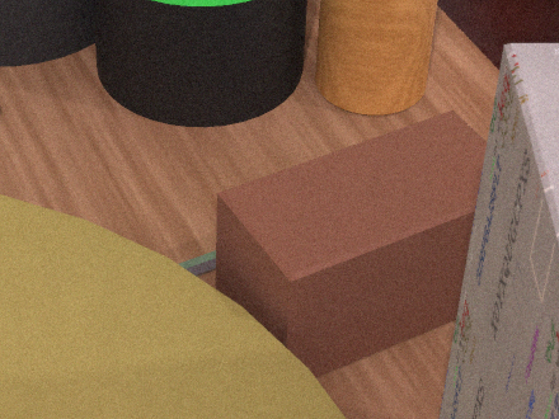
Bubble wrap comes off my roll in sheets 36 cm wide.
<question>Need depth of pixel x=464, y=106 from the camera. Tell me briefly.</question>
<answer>42.3 cm.</answer>
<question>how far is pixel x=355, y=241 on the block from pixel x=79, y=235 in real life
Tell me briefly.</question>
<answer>Around 6.6 cm.</answer>
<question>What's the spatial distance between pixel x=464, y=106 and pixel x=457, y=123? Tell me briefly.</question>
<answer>About 6.7 cm, straight-line.</answer>
